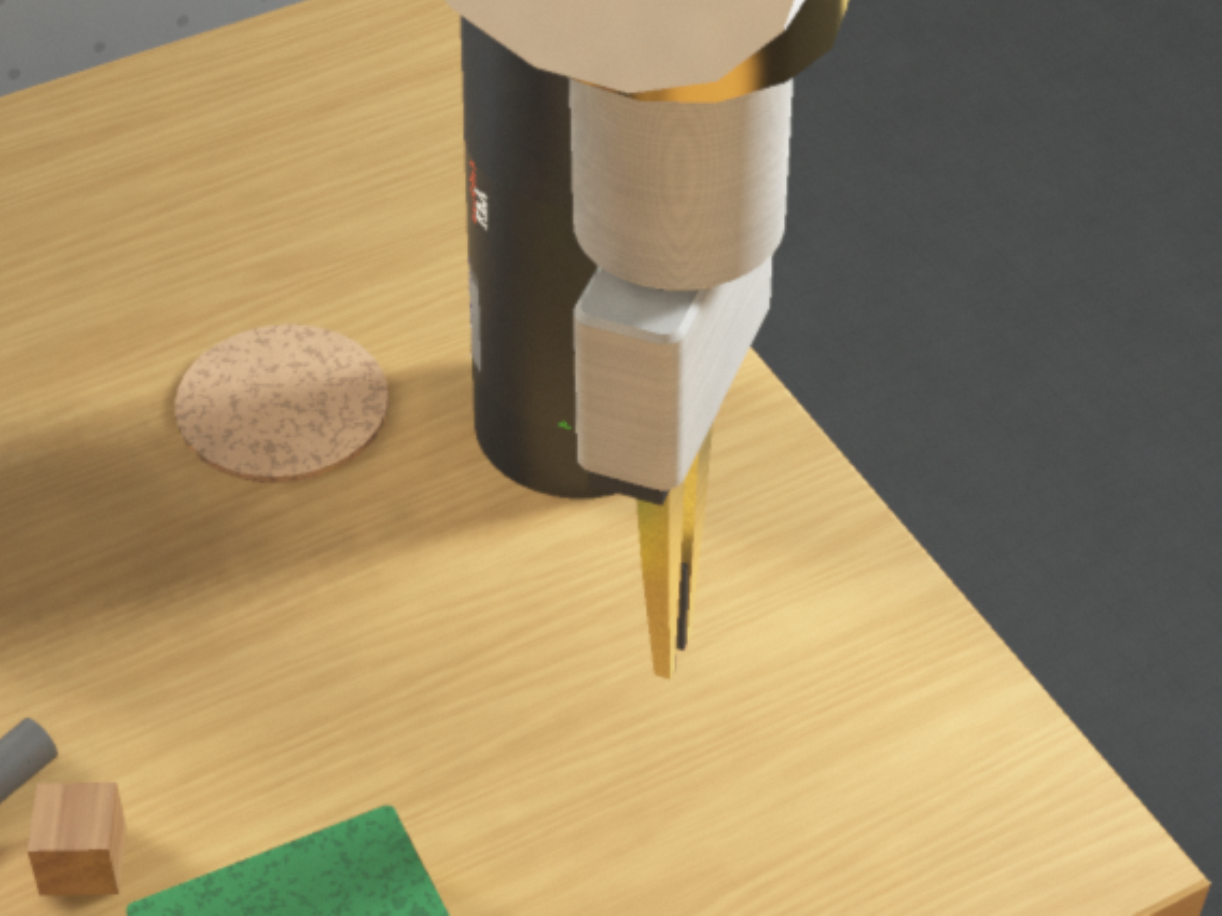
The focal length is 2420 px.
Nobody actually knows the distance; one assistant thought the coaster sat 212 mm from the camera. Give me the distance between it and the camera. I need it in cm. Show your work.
Actual span ≈ 8.7 cm
Edge pixels: (175, 404), (386, 404)
Span in pixels = 386 - 175 = 211 px
Distance from the camera = focal length * actual span / span in pixels = 2420 * 8.7 / 211 = 99.8 cm
